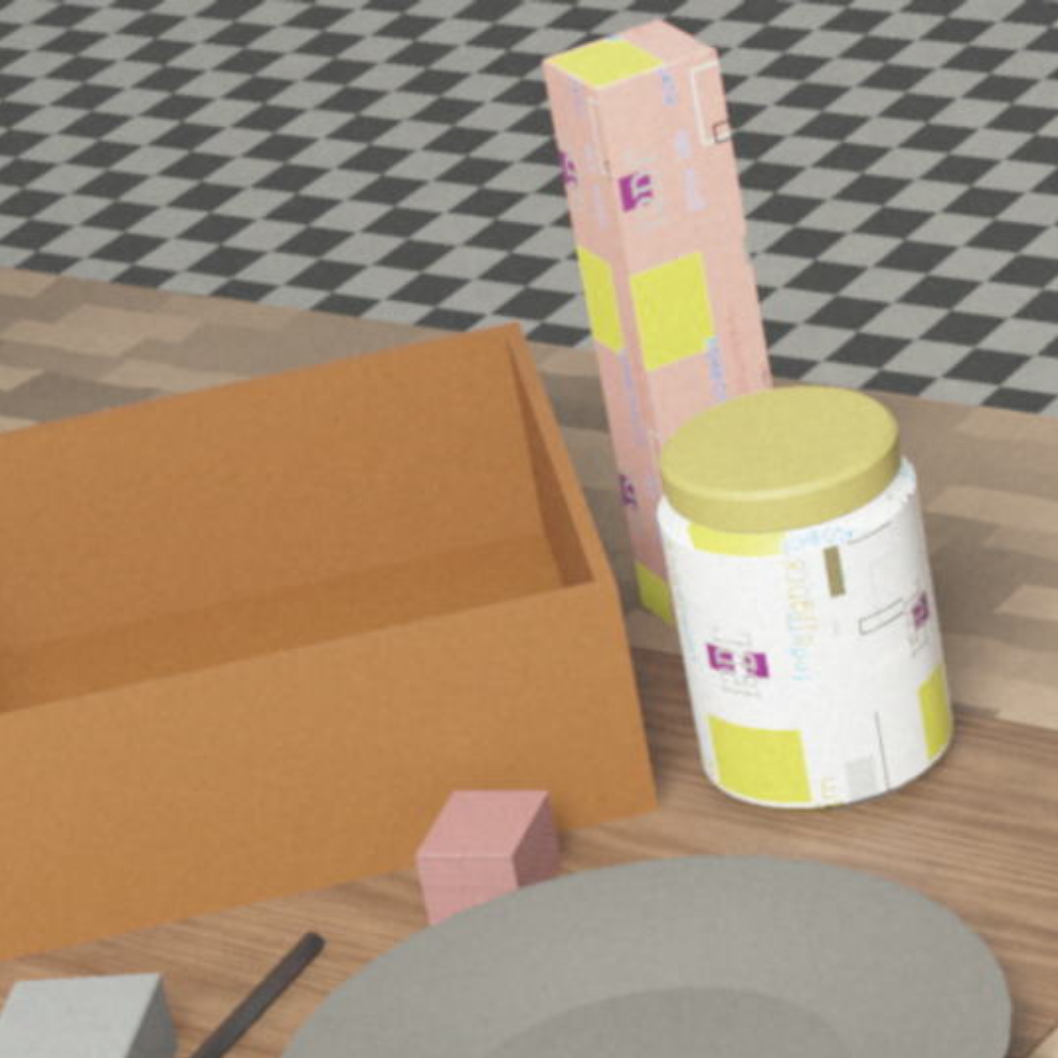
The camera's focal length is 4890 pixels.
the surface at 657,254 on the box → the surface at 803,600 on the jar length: 0.5 ft
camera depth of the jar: 4.9 ft
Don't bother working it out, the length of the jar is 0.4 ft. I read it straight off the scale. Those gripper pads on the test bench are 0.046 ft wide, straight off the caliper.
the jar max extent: 0.4 ft
